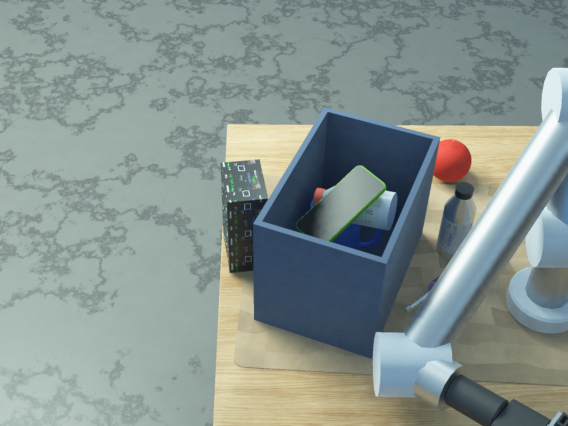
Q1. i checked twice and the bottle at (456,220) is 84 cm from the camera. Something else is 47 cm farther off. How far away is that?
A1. 131 cm

